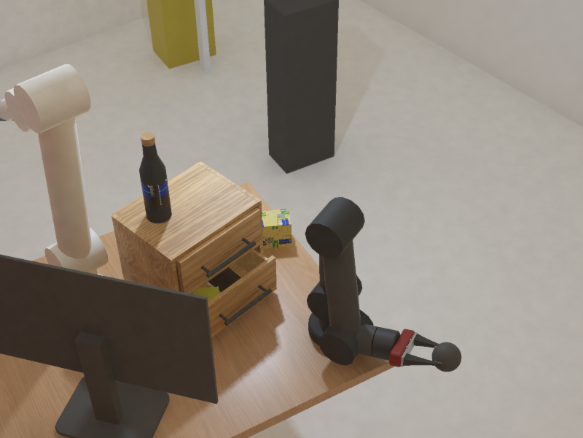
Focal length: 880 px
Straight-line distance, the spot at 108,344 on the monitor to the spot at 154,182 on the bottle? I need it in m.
Around 0.39 m, point to point.
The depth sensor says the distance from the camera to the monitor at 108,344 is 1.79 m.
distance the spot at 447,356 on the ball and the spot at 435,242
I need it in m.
I get 1.66 m.
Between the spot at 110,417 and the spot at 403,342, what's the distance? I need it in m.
0.67 m
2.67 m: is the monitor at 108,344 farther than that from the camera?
no
